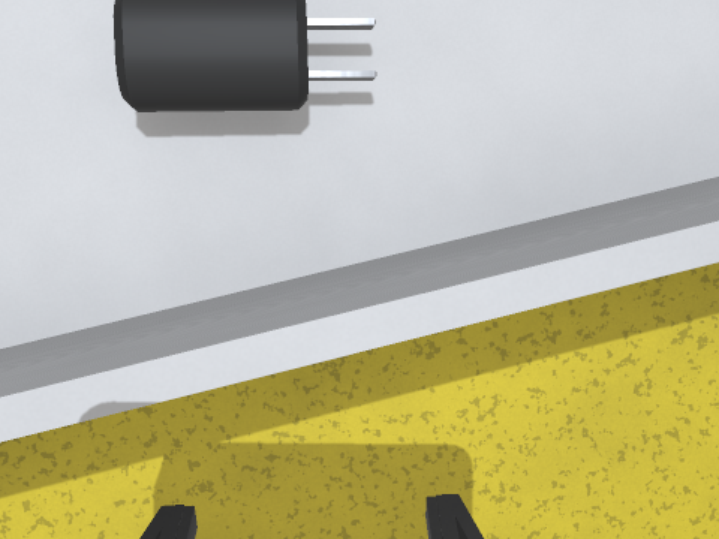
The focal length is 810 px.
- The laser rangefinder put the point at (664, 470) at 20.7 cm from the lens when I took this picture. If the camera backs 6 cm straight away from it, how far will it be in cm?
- That would be 26.7 cm.
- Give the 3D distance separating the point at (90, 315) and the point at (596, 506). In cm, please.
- It comes to 13.4 cm.
